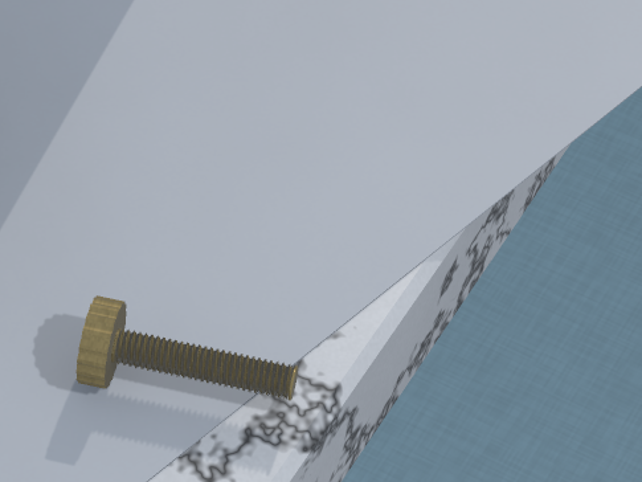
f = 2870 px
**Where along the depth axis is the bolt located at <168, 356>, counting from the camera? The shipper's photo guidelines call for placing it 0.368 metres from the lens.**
0.458 metres

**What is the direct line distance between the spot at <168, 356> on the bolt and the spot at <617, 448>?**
1.122 metres

